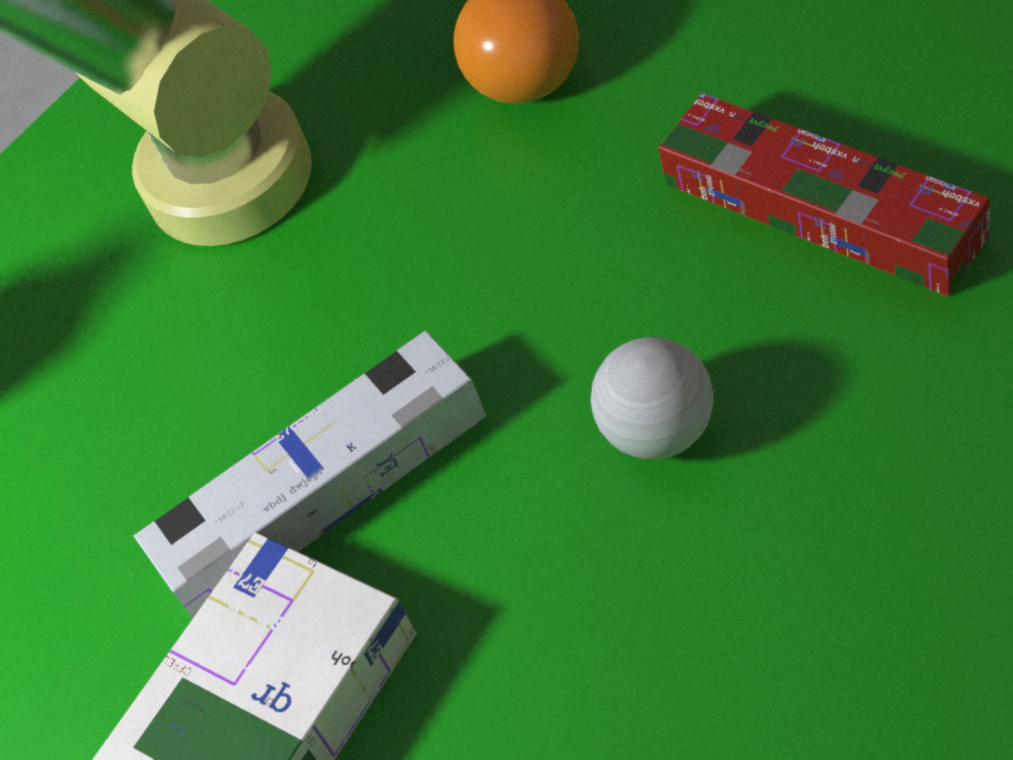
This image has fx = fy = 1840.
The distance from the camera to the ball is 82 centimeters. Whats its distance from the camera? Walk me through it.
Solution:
Depth ~ 82.0 cm (as stated)
There's nothing to calculate: the depth is 82.0 cm.
